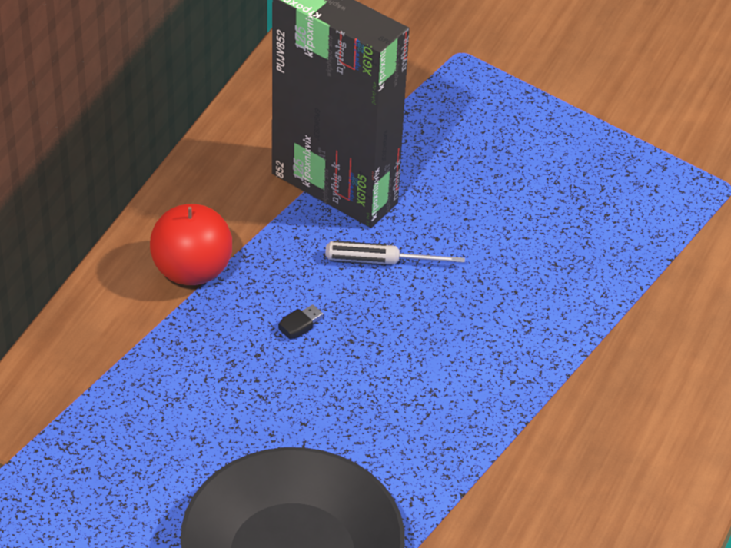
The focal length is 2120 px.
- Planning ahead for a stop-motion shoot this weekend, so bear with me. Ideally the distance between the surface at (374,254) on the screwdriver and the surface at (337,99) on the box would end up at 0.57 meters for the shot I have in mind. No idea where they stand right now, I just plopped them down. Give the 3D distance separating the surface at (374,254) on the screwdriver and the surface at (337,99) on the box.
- It comes to 0.12 meters.
